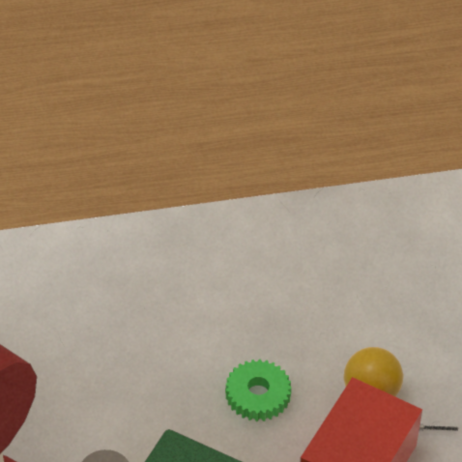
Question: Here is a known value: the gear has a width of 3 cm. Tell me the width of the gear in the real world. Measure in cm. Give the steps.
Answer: Physical size ≈ 3.0 cm (your figure)
There's nothing to calculate: the width is 3.0 cm.
